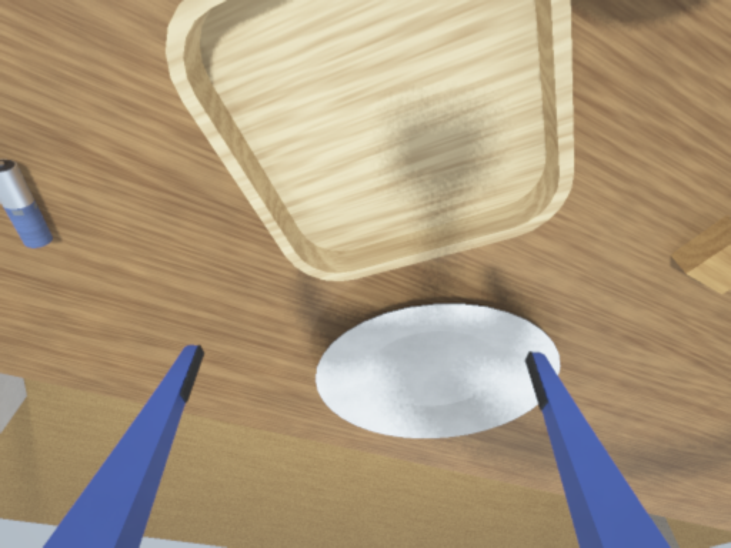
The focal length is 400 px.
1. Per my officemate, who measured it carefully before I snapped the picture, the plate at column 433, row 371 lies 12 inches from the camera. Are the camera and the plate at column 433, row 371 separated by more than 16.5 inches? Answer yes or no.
no
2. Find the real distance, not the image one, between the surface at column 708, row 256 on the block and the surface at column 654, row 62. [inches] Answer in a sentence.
The direct distance between the surface at column 708, row 256 on the block and the surface at column 654, row 62 works out to 4.4 inches.
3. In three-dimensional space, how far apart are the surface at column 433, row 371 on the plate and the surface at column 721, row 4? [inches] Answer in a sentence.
Taking depth into account, the surface at column 433, row 371 on the plate and the surface at column 721, row 4 are 9.7 inches apart.
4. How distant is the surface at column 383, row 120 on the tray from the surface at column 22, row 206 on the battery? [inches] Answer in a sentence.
The 3D distance between the surface at column 22, row 206 on the battery and the surface at column 383, row 120 on the tray comes to 7.2 inches.
